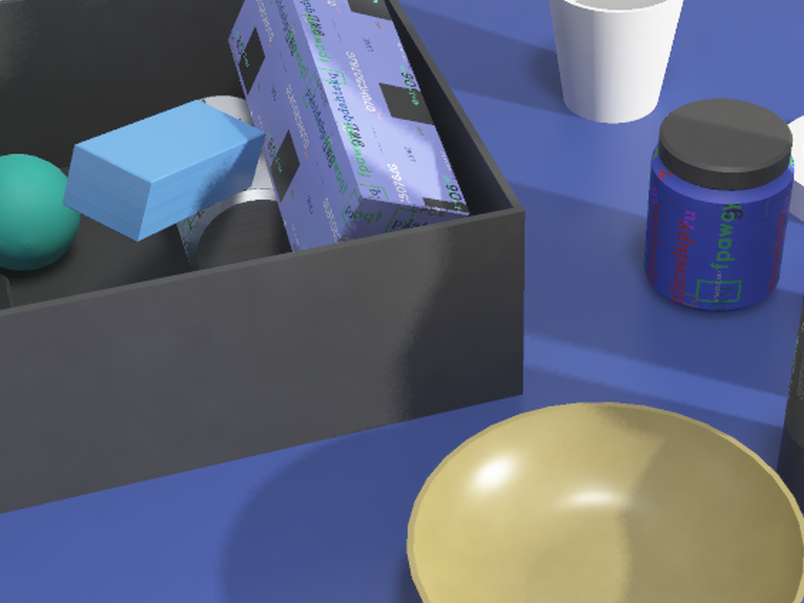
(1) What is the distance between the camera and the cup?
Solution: ~102.6 centimeters
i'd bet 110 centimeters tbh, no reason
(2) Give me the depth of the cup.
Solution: ~102.6 centimeters
